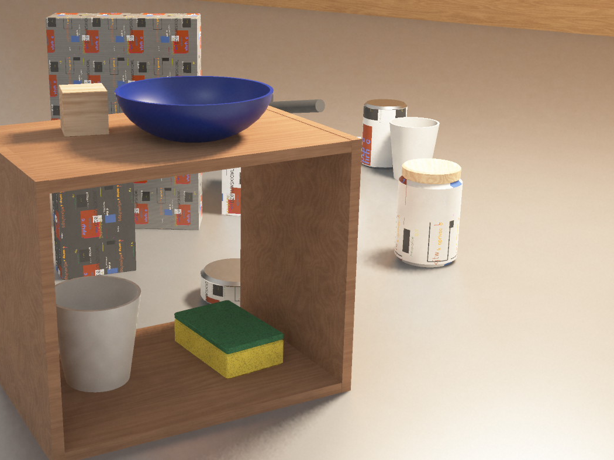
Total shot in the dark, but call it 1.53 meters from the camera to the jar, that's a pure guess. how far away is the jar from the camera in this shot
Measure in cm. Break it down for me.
Real size ≈ 13.9 cm
Edge pixels: (425, 267), (431, 158)
Size in the image = √((431 − 425)² + (267 − 158)²) = 109 px
Focal length ≈ 990 px
Depth = focal length × real size ÷ size in the image = 990 × 13.9 ÷ 109 = 126.2 cm
